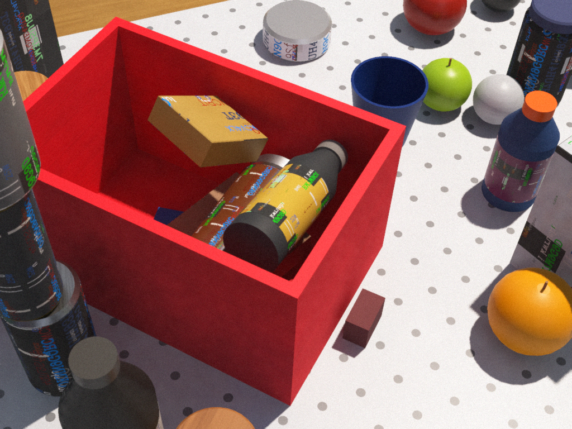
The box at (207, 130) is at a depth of 68.4 cm.
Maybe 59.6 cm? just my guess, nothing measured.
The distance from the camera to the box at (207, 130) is 68.4 cm.
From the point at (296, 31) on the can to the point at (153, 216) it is 30.6 cm.
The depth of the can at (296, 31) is 98.6 cm.
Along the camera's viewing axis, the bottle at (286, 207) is 63.6 cm out.
